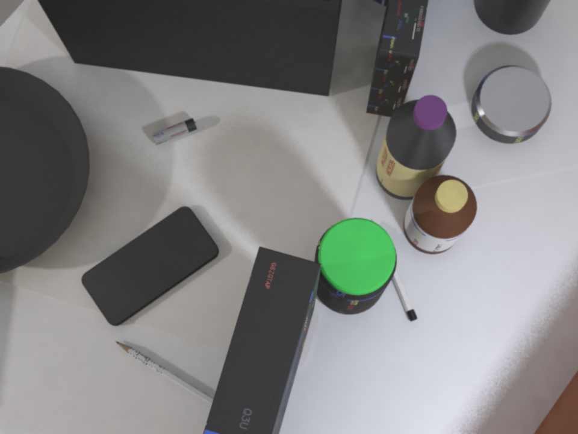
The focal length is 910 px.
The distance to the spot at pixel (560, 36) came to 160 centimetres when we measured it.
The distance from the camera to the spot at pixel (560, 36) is 160 centimetres.
